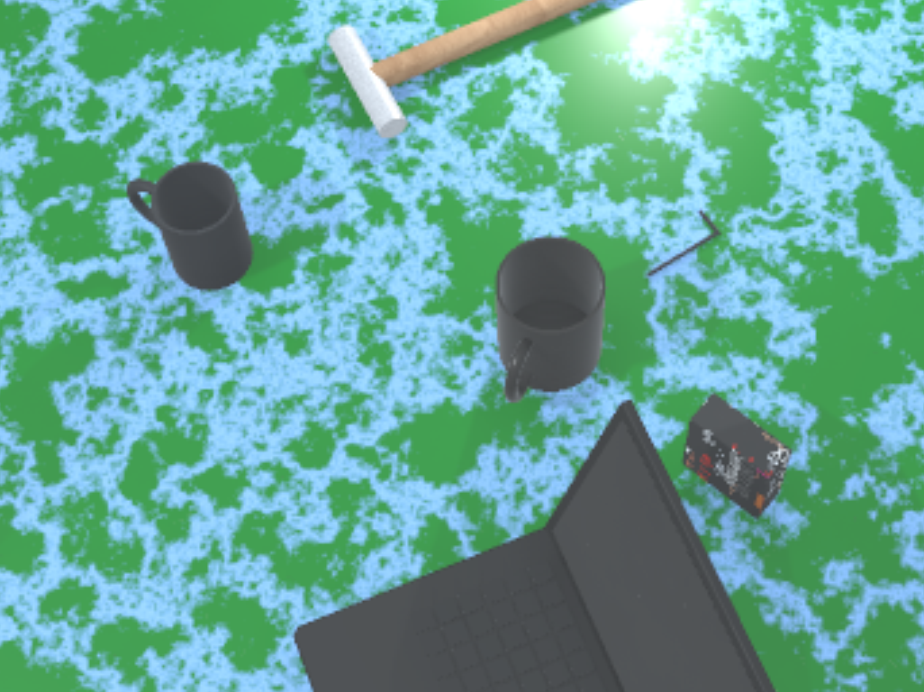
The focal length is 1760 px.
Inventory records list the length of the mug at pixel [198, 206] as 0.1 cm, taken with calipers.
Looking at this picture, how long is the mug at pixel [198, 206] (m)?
That 0.1 cm doesn't fit this picture. I'd estimate 0.1 meters.
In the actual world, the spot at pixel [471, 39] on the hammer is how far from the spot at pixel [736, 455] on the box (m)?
0.47 meters
